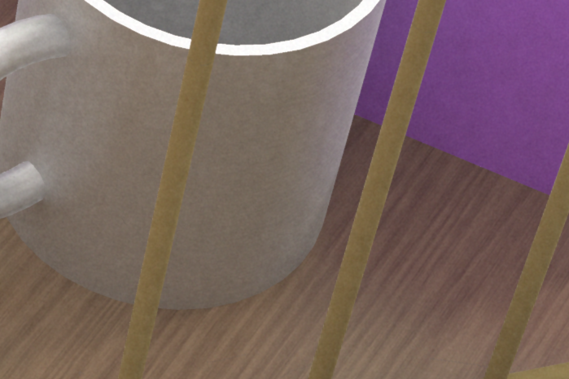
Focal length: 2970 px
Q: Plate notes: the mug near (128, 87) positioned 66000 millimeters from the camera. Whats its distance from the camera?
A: It looks closer to 655 millimeters, so I'd double-check that 66000 millimeters.
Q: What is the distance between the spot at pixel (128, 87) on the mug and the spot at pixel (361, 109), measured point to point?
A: 117 millimeters.
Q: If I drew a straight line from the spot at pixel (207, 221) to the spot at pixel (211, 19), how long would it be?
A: 133 millimeters.
